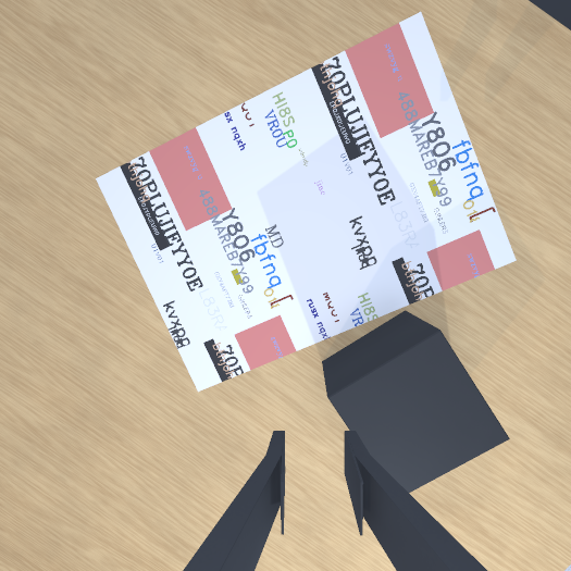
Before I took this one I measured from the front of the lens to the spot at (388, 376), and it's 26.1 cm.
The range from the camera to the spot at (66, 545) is 40.2 cm.
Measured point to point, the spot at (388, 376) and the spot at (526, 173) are 25.6 cm apart.
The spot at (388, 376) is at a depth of 26.1 cm.
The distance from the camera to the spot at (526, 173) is 32.7 cm.
